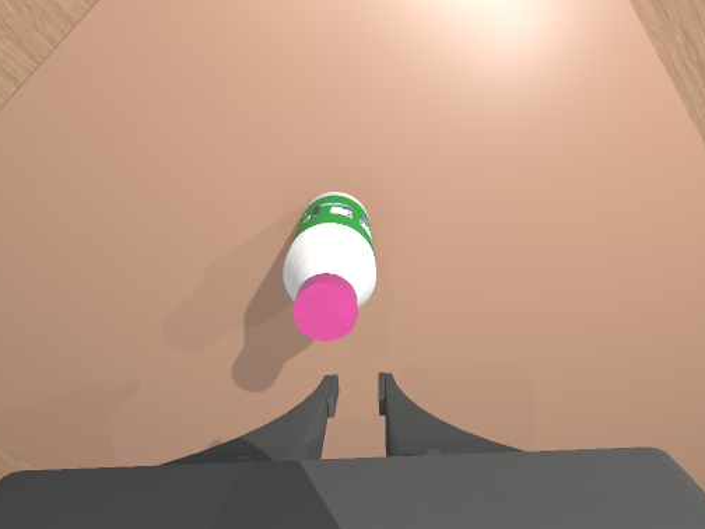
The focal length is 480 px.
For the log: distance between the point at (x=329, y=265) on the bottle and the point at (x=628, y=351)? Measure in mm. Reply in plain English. My estimate is 326 millimeters.
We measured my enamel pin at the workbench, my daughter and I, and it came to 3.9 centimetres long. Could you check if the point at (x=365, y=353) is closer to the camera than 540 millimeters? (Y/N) Y
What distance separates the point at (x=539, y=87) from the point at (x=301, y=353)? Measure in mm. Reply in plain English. Around 281 millimeters.
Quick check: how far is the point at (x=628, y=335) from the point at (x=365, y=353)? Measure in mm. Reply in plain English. About 236 millimeters, straight-line.
